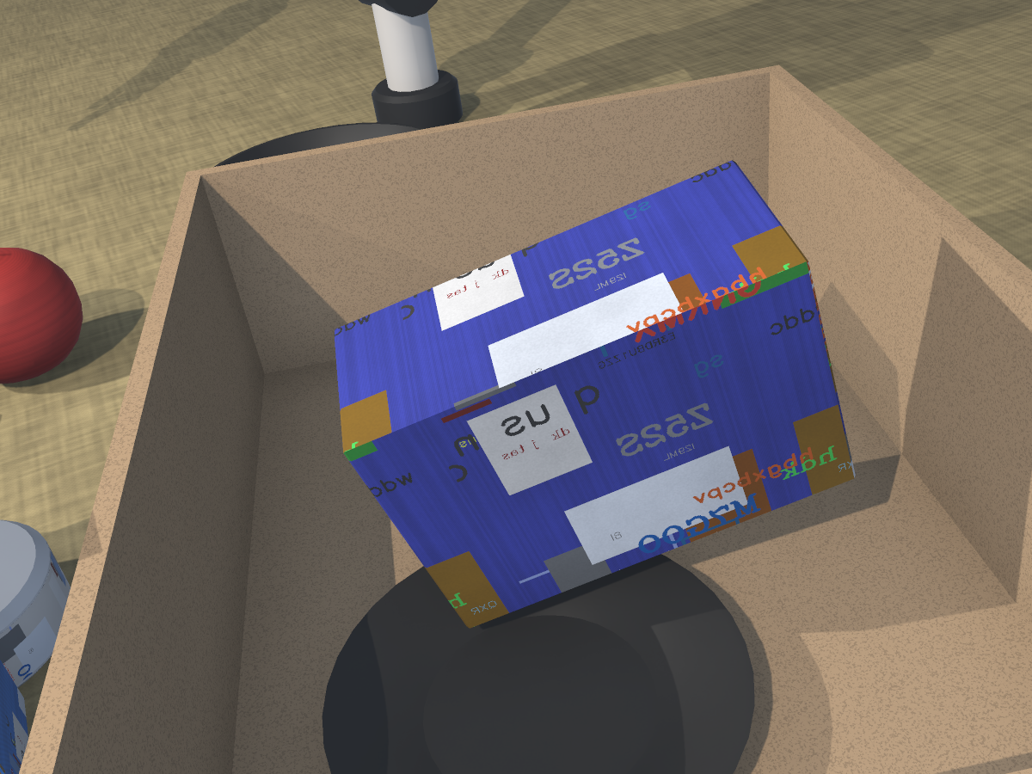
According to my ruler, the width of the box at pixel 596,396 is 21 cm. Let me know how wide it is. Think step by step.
Physical span ≈ 21.0 cm (your figure)
No estimate is needed, so the answer is 21.0 cm.
